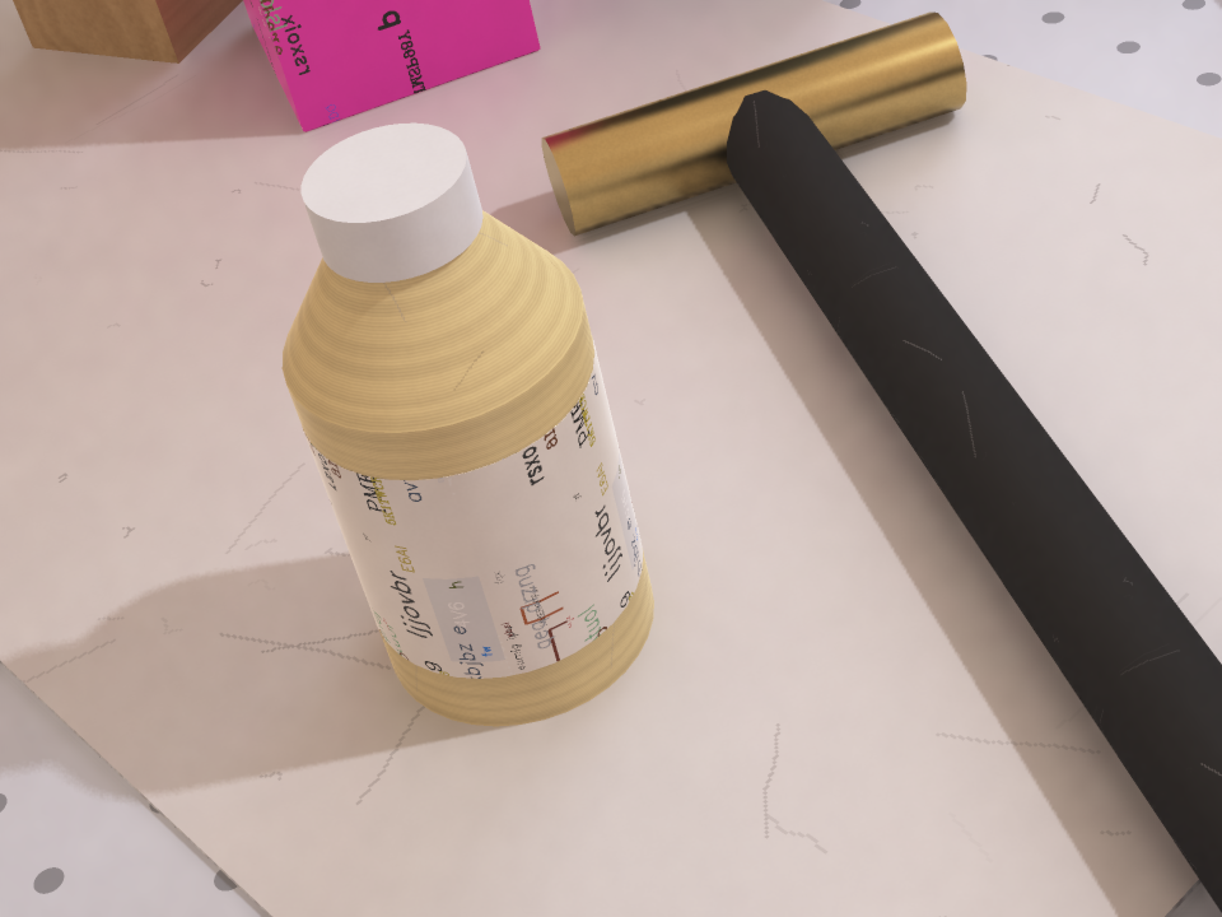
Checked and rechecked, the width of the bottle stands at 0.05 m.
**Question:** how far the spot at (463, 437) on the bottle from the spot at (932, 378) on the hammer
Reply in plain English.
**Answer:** 0.106 m

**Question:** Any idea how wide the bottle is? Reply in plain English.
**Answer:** The answer is 0.05 m.

